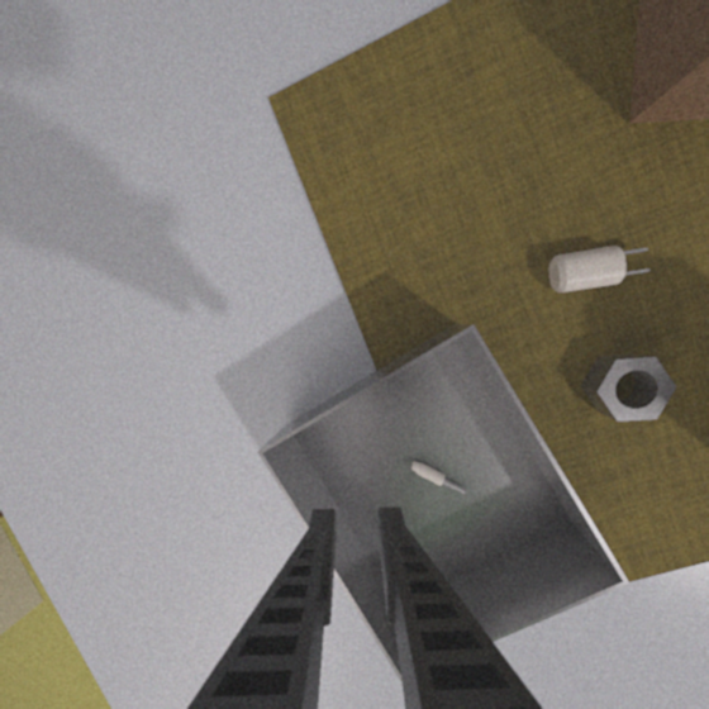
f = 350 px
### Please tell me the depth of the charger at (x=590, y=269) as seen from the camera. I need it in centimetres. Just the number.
21.1

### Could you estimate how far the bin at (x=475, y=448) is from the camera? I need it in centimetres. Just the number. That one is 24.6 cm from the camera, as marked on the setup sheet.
24.6

